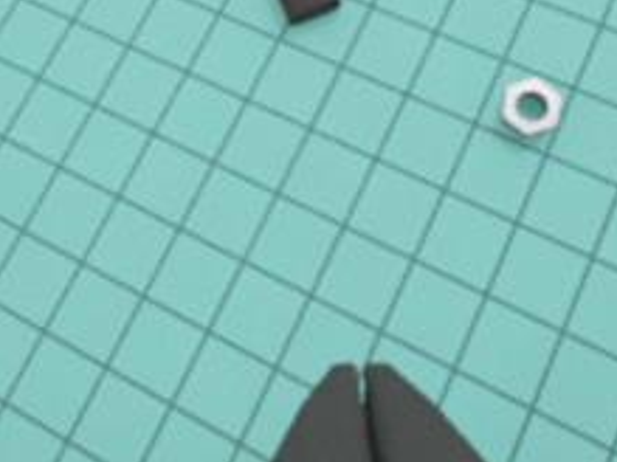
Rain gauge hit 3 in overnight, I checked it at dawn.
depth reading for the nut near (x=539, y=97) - 7 in.
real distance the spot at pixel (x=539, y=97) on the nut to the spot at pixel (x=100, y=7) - 5 in.
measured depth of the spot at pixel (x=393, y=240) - 7 in.
